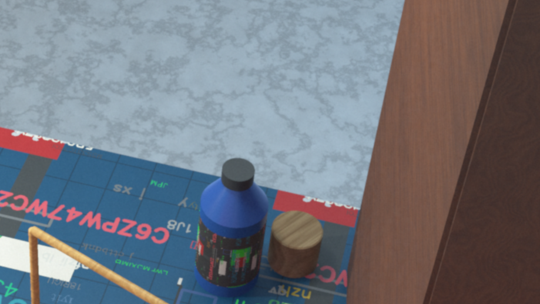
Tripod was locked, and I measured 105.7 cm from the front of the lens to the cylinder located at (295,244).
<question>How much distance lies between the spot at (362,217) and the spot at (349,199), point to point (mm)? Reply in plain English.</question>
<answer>It comes to 1172 mm.</answer>
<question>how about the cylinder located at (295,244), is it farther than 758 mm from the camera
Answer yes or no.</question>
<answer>Yes</answer>
